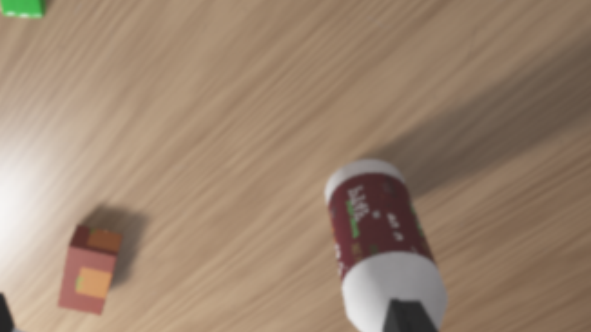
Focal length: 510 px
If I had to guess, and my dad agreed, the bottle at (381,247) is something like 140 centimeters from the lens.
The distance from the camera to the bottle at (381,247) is 32.9 centimeters.
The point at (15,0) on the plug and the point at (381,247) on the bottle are 27.2 centimeters apart.
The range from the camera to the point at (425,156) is 39.9 centimeters.
